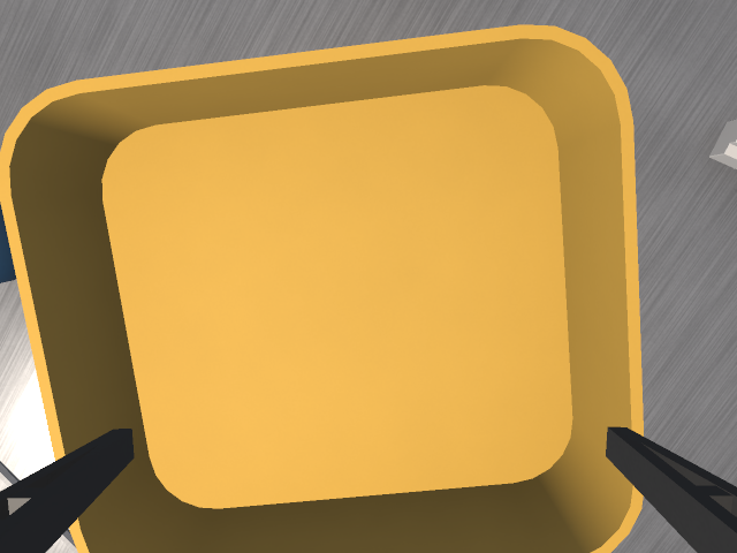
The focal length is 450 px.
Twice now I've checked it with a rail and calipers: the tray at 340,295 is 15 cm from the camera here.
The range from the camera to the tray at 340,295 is 15 cm.
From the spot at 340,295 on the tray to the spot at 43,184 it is 8.9 cm.
